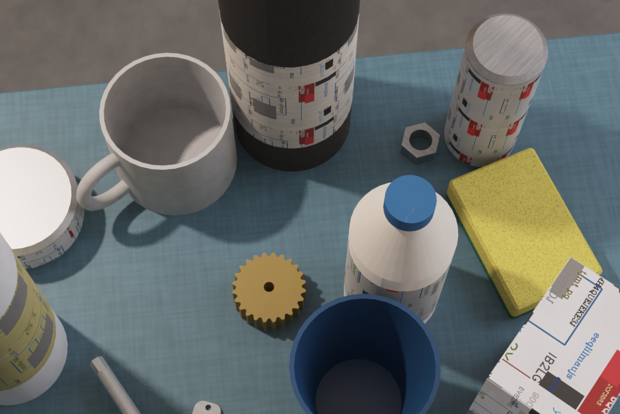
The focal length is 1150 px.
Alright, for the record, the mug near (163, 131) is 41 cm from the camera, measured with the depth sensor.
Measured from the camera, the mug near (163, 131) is 41 cm away.
